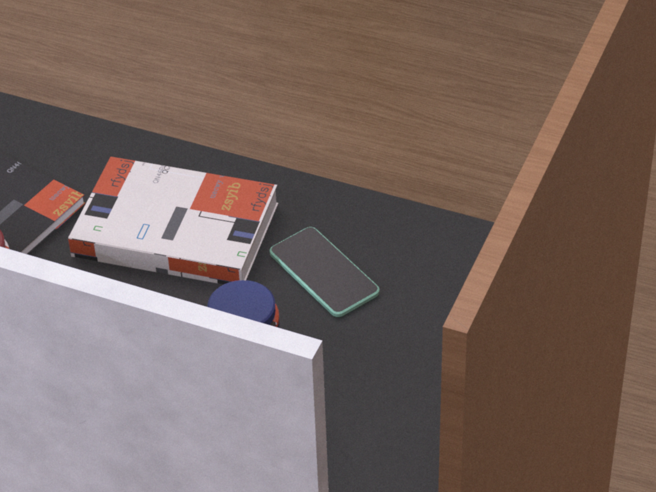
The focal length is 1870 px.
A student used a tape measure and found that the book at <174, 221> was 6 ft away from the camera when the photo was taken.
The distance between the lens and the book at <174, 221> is 6 ft.
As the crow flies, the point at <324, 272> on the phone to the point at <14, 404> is 2 ft.
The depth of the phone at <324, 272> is 6 ft.
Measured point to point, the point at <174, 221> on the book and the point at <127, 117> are 4 ft apart.
